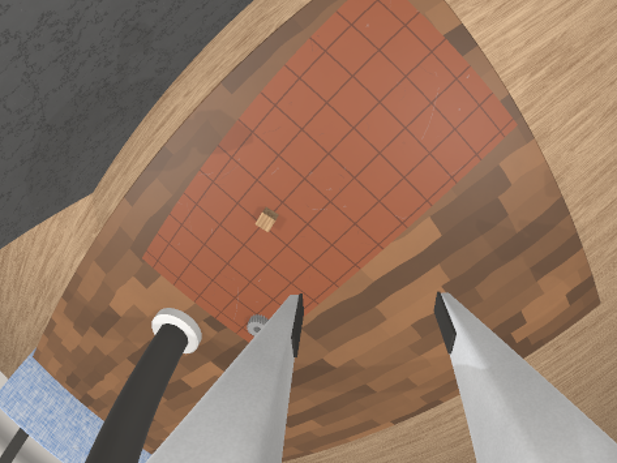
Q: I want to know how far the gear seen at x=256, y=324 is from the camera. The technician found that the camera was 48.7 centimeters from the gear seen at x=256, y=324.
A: 48.7 centimeters.
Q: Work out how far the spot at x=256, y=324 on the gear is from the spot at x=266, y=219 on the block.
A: Roughly 17.5 centimeters.
